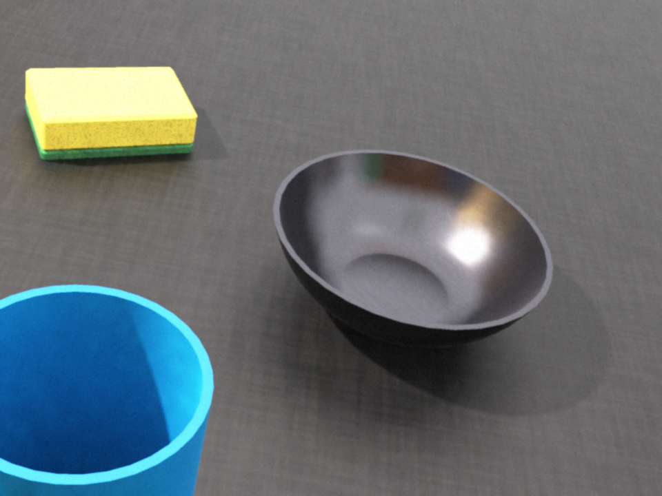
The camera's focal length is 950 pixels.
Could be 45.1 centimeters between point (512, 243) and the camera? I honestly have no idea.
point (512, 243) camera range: 51 centimeters.
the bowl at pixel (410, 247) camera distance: 53.2 centimeters.
